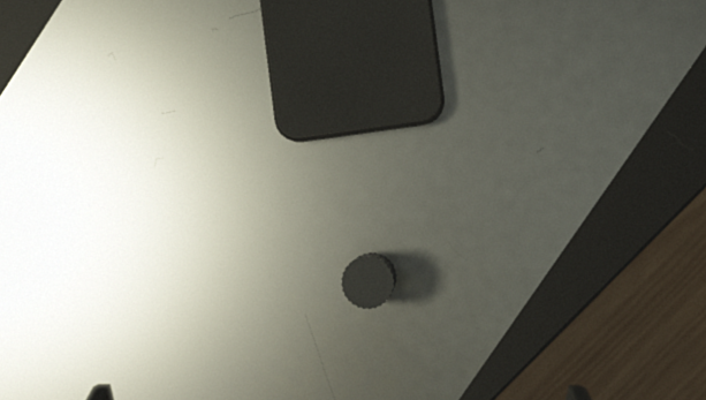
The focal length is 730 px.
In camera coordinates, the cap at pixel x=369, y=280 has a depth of 31 centimeters.
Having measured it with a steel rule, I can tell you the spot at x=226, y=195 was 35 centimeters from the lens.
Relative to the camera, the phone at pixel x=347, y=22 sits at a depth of 33 centimeters.
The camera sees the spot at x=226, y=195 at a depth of 35 centimeters.
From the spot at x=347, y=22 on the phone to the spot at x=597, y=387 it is 84 centimeters.
